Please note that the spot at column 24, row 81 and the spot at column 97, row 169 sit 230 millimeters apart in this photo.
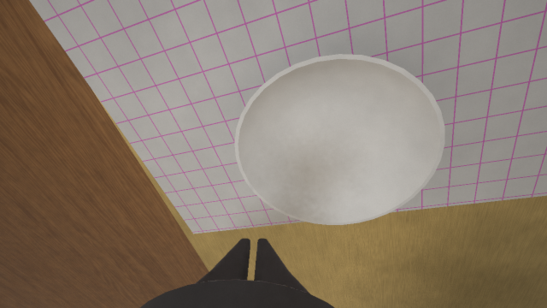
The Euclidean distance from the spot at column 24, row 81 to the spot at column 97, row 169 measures 230 millimeters.
